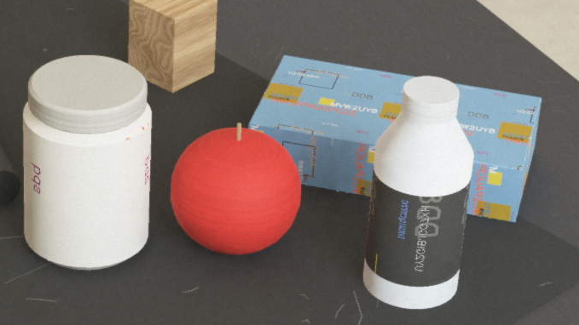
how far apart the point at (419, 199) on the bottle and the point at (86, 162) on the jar Around 7.1 in.
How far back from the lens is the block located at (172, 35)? Around 49.7 in.
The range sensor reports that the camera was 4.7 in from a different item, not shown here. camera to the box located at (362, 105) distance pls Around 47.7 in.
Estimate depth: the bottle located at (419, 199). Around 41.7 in.
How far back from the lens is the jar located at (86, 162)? Around 41.9 in.
